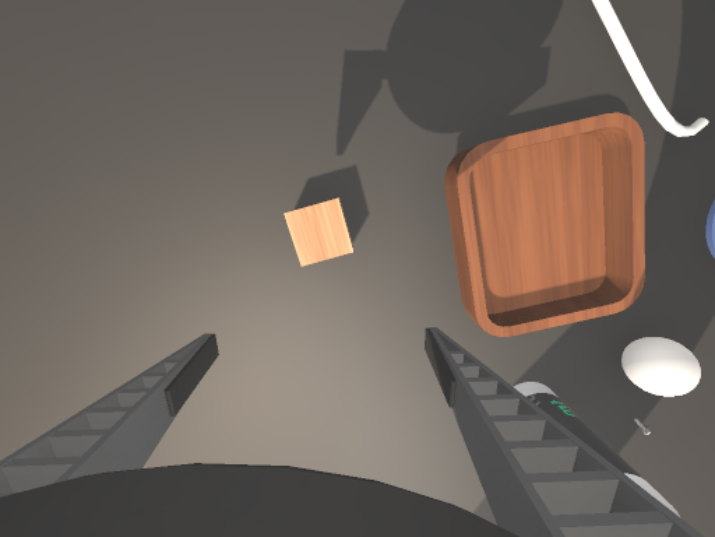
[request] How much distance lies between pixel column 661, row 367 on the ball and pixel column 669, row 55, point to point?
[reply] 21.1 cm.
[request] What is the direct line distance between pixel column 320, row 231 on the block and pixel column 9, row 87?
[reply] 21.9 cm.
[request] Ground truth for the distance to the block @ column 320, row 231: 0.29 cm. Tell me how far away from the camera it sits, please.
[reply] I think there's been a mix-up: it looks like 19 cm, not 0.29 cm.
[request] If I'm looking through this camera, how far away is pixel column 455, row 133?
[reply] 21.2 cm.
